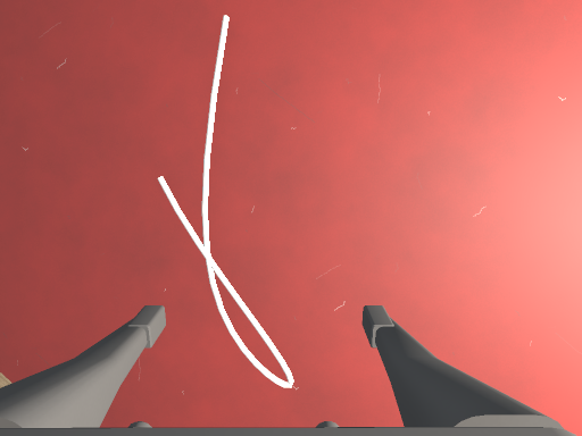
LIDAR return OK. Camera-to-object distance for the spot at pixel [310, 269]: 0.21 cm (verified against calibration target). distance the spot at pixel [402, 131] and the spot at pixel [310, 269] around 0.104m
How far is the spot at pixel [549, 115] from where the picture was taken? around 0.199m
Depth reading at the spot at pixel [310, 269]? That 0.21 cm doesn't fit this picture. I'd estimate 0.215m.
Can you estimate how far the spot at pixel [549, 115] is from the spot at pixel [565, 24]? around 0.053m
